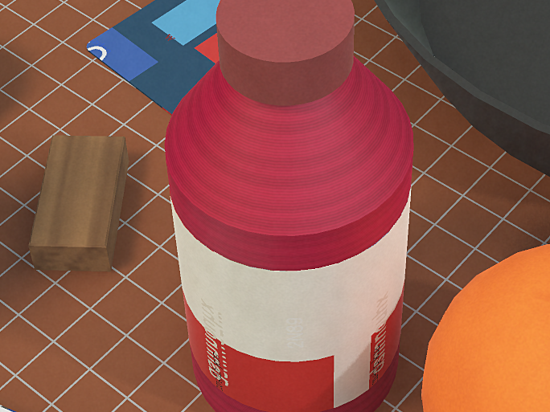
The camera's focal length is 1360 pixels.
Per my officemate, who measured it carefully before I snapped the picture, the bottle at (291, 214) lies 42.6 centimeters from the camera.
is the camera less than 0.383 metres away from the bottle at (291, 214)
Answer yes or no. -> No.
